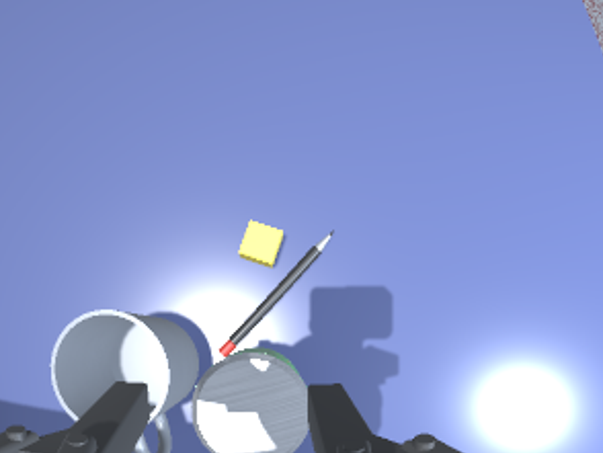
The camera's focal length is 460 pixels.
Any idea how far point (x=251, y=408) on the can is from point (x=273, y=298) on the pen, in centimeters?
About 12.6 centimeters.

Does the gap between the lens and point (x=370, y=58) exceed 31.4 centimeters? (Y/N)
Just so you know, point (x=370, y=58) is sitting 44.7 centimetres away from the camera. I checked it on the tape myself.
Y.

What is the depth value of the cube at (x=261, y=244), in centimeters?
About 36.8 centimeters.

